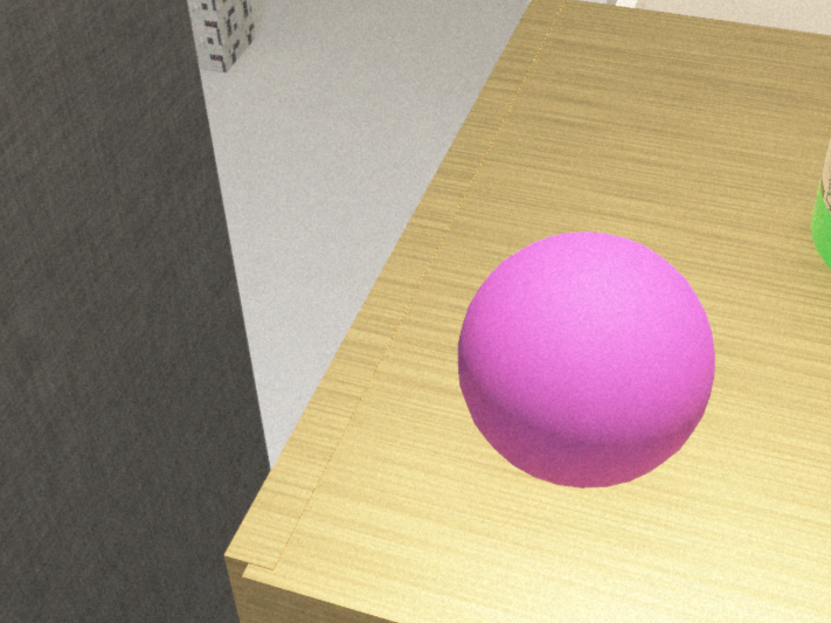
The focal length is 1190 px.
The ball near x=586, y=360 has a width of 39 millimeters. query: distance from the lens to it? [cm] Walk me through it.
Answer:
Physical size ≈ 3.9 cm (given)
Endpoints: (458, 365), (715, 354)
Size in the image = √((715 - 458)² + (365 - 354)²) = 257 px
Depth = focal length · physical size / size in the image = 1190 · 3.9 / 257 = 18.1 cm
